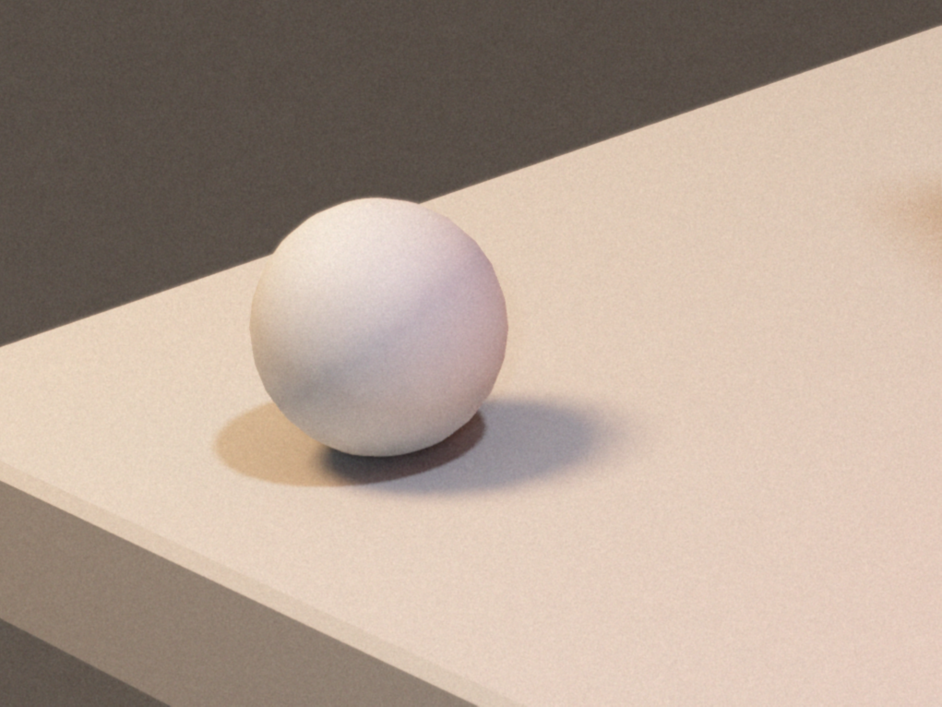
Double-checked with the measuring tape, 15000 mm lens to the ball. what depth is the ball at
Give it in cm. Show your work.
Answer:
15000 mm can't be right, so I'll go by the picture.
Actual size: about 3.9 cm
Endpoints: (259, 375), (497, 280)
Size in pixels = sqrt((497 - 259)^2 + (375 - 280)^2) = 256 px
Focal length: about 5100 px
Distance from the camera = focal length * actual size / size in pixels = 5100 * 3.9 / 256 = 77.7 cm
